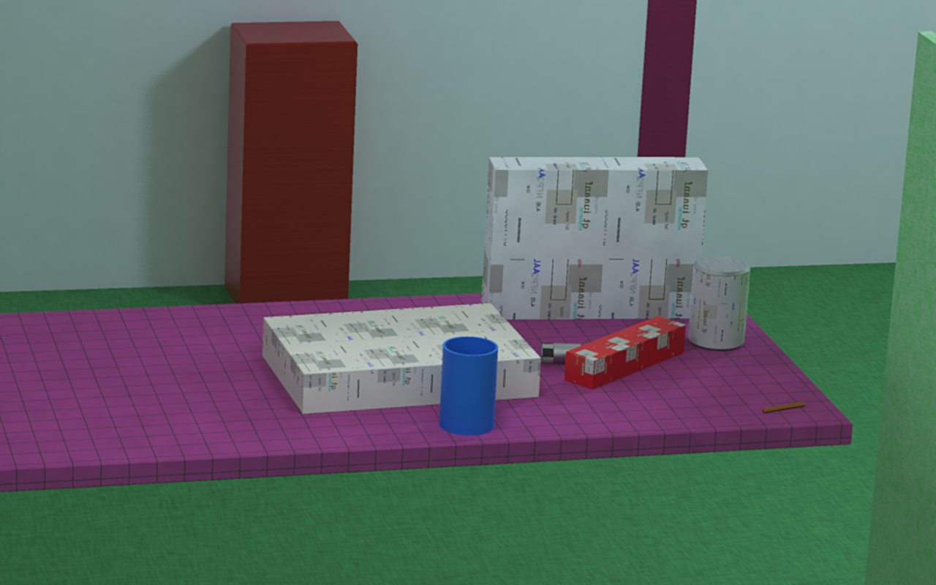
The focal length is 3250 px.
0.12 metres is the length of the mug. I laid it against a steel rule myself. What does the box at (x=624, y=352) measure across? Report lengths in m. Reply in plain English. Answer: 0.06 metres
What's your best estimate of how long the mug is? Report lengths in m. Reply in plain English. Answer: The stated value is 0.12 metres.
